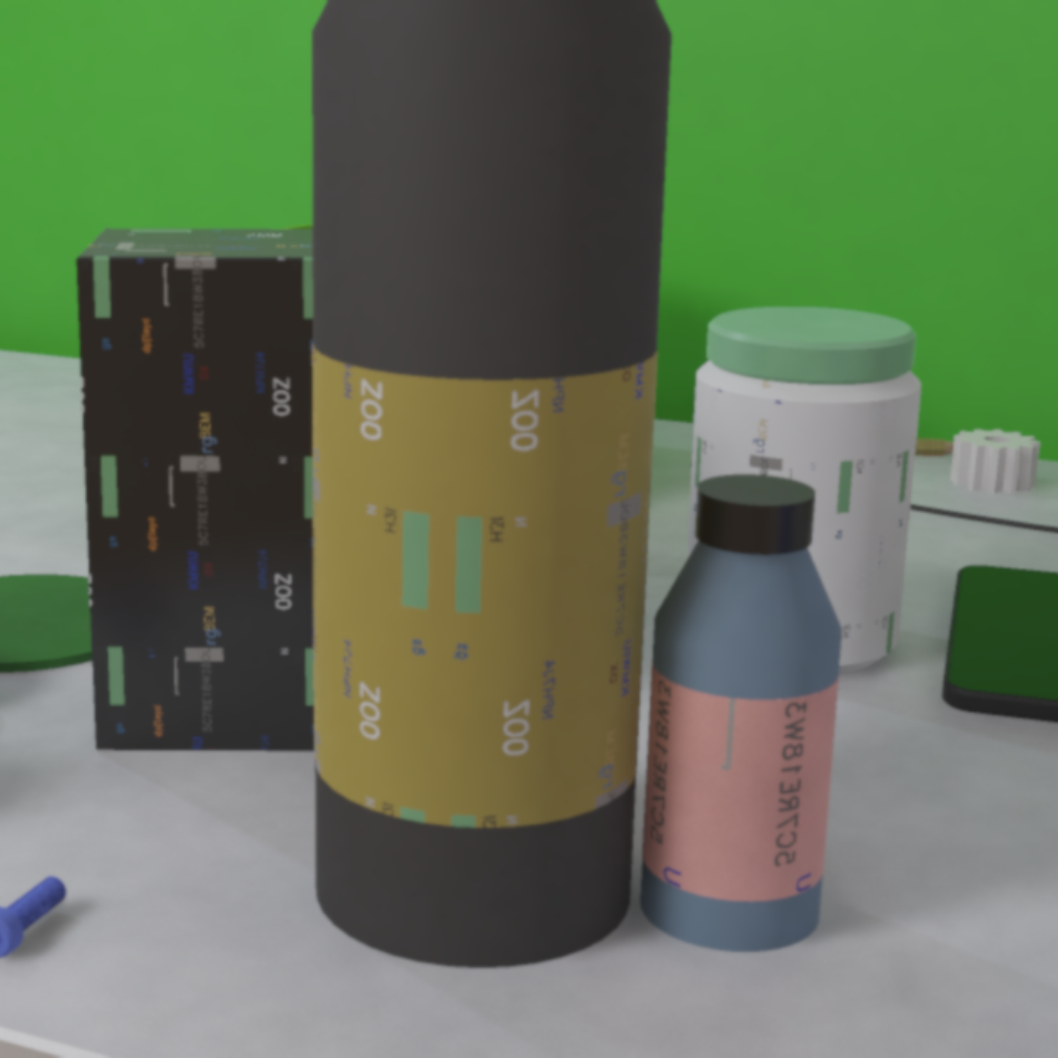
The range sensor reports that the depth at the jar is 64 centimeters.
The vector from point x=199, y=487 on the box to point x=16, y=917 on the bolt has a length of 15.3 centimeters.
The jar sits 64 centimeters from the camera.
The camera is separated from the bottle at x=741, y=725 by 46.8 centimeters.
